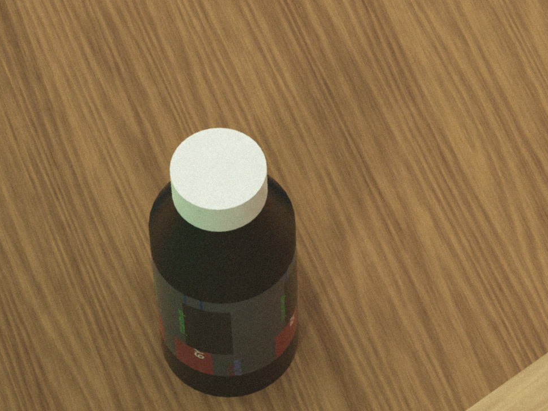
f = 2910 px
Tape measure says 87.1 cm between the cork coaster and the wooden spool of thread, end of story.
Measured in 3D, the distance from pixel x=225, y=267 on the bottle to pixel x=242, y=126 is 13.3 cm.
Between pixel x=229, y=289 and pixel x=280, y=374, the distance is 7.2 cm.
